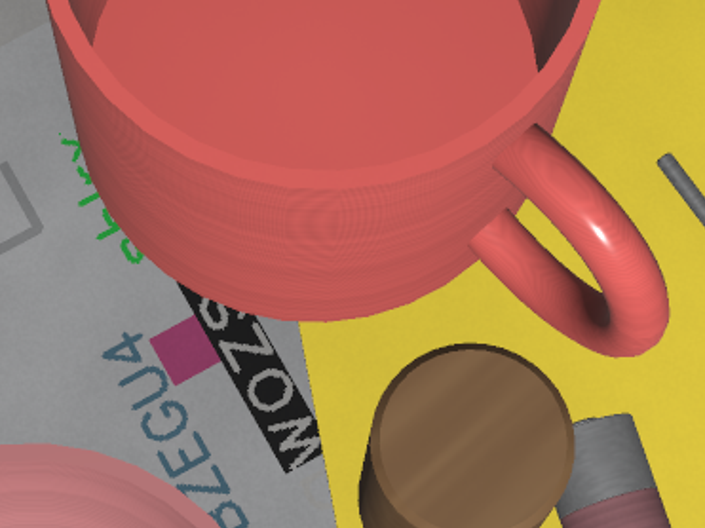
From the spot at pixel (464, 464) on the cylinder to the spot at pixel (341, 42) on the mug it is 10.6 cm.
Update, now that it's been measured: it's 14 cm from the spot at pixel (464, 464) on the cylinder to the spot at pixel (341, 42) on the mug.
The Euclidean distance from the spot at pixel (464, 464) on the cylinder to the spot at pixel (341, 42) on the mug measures 14 cm.
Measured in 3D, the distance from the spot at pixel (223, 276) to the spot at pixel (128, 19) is 8 cm.
